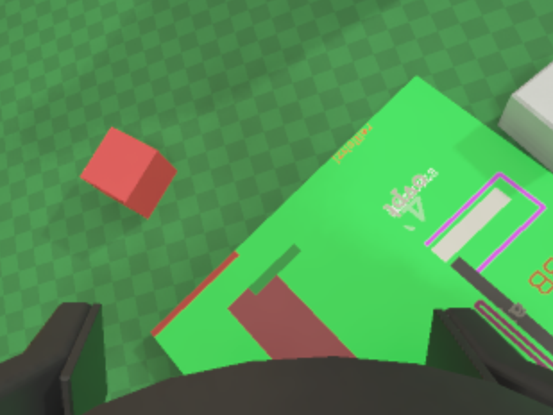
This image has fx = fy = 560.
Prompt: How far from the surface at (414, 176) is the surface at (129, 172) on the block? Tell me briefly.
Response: 0.108 m

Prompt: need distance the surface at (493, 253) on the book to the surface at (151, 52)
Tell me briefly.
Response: Straight line: 0.171 m.

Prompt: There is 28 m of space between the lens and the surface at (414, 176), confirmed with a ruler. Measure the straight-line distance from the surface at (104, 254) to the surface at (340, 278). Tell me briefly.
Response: It comes to 0.102 m.

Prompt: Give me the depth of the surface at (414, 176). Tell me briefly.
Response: 28 m can't be right. It looks like about 0.214 m.

